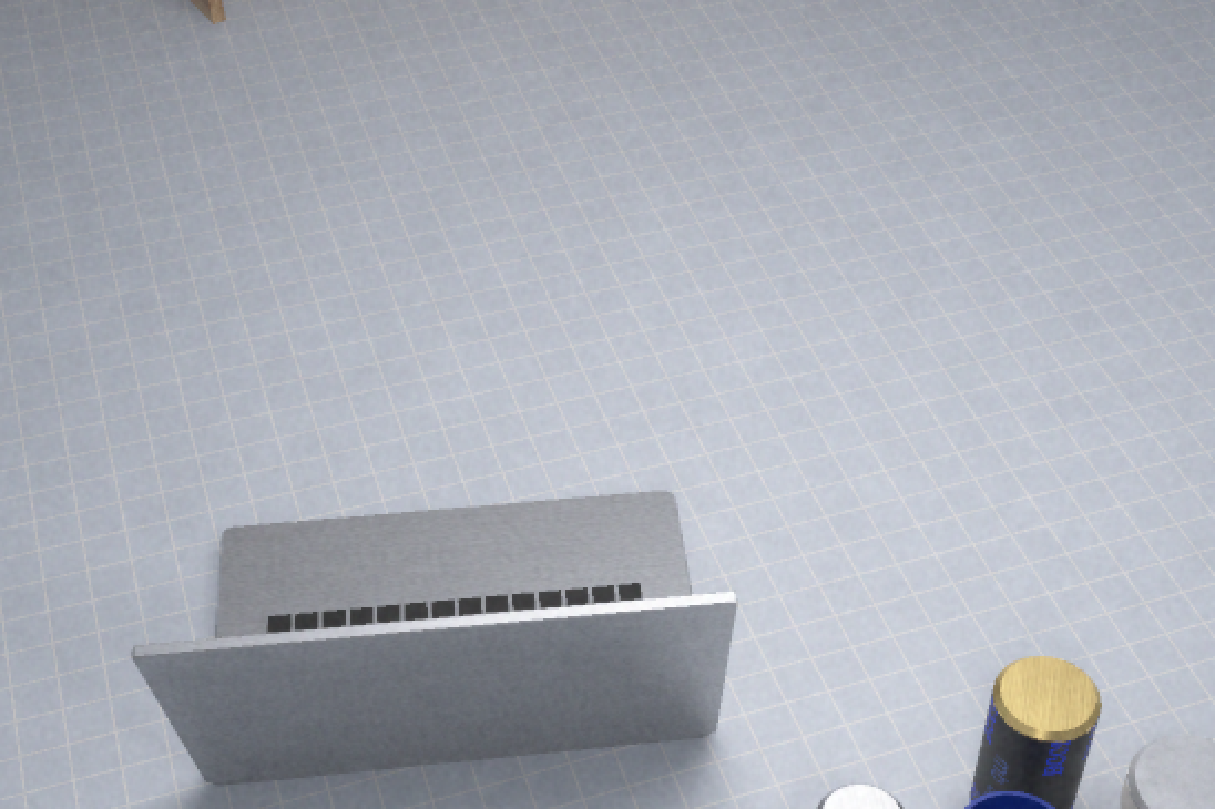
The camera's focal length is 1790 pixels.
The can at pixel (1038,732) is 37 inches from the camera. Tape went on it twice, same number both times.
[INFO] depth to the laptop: 36 inches.
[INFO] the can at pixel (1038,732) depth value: 37 inches.
